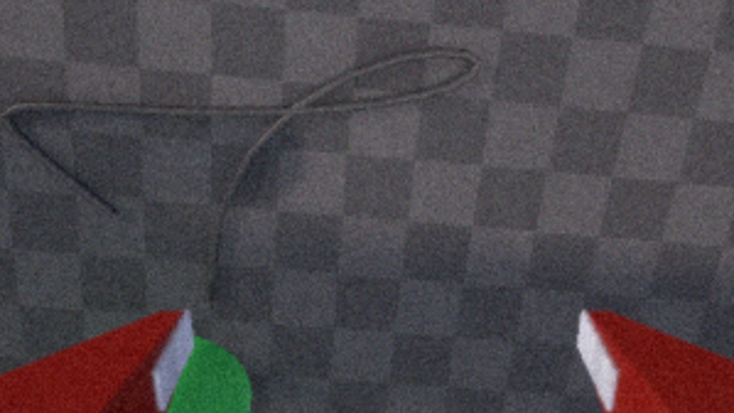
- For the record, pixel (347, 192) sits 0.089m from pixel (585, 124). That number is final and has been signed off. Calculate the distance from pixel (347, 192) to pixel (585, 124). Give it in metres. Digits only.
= 0.089
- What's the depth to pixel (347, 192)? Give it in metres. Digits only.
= 0.226
